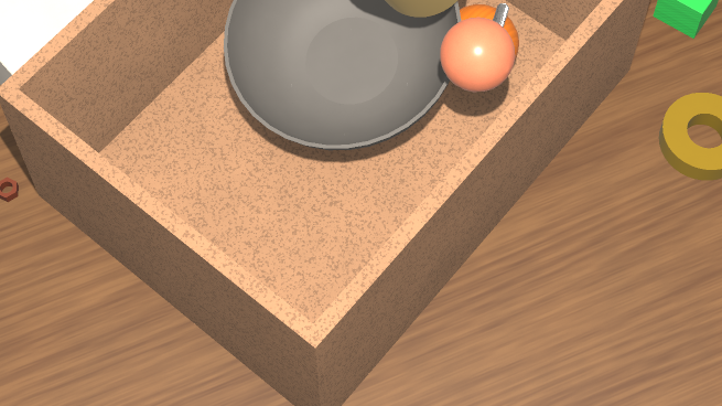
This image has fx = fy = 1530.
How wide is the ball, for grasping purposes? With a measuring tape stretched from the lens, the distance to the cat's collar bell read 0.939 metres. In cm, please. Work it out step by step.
Depth: about 114.4 cm
Edges: (440, 54), (514, 54)
Size in the image = 514 - 440 = 74 px
Real size = depth * size in the image / focal length = 114.4 * 74 / 1530 = 5.5 cm
